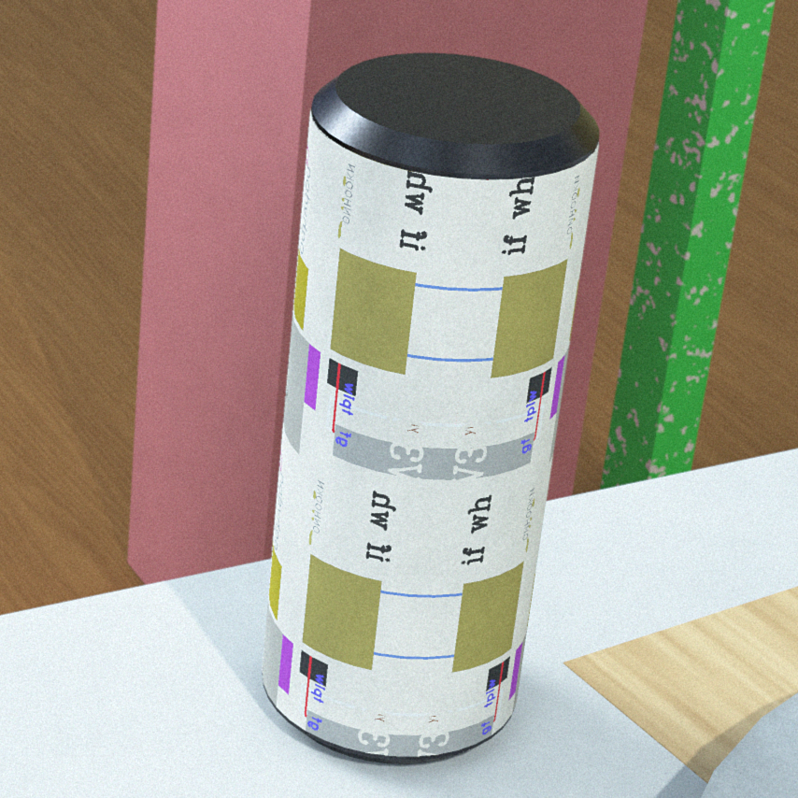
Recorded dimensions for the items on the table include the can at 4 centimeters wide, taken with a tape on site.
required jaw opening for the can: 4 centimeters
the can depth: 34 centimeters
